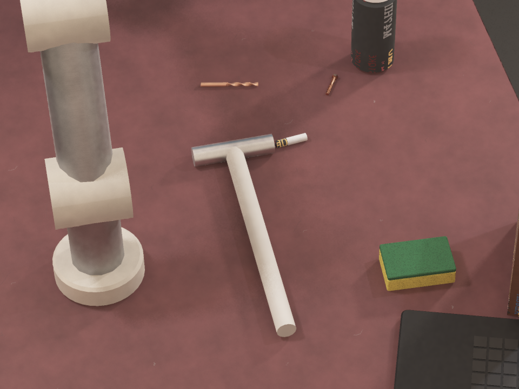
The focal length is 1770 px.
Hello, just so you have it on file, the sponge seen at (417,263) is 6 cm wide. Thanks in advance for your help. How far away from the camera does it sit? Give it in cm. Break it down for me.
True span = 6.0 cm (from the question)
Edges: (414, 239), (420, 286)
Span in the image = √((420 − 414)² + (286 − 239)²) = 47 px
Distance = focal length × true span ÷ span in the image = 1770 × 6.0 ÷ 47 = 226.0 cm
